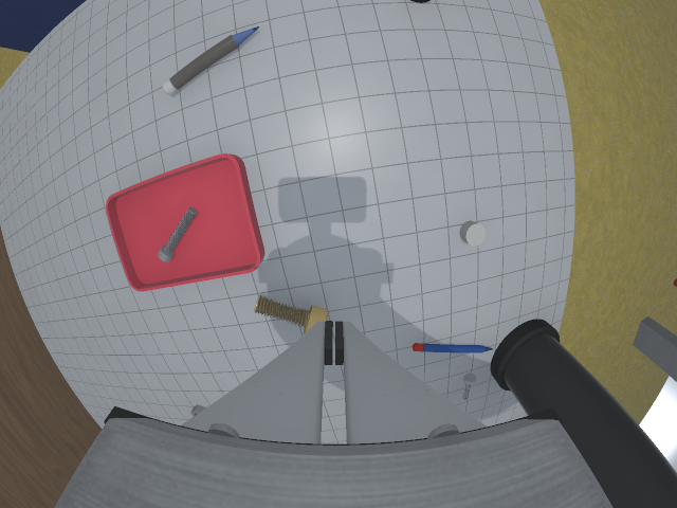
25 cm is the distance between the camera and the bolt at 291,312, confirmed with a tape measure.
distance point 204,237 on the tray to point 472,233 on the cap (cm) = 25
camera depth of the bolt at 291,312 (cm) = 25
